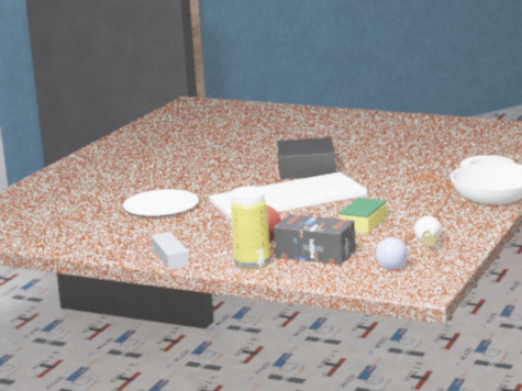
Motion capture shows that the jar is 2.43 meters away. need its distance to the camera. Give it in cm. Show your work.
Depth: about 243.0 cm (as stated)
No estimate is needed, so the answer is 243.0 cm.
